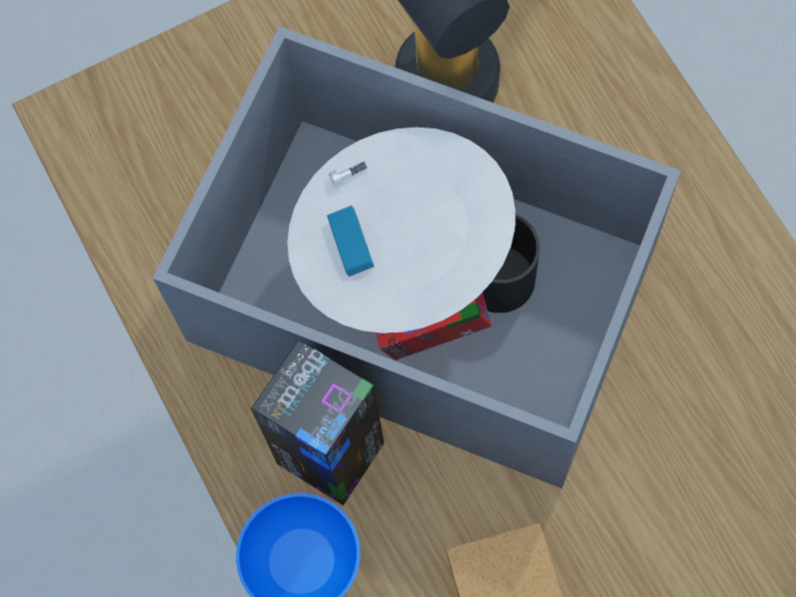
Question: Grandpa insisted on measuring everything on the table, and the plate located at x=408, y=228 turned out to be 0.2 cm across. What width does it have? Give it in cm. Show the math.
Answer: 0.2 cm can't be right, so I'll go by the picture.
Depth ≈ 132.9 cm
Endpoints: (321, 310), (482, 149)
Size in pixels = √((482 - 321)² + (310 - 149)²) = 228 px
Focal length ≈ 1520 px
Actual size = depth · size in pixels / focal length = 132.9 · 228 / 1520 = 19.9 cm
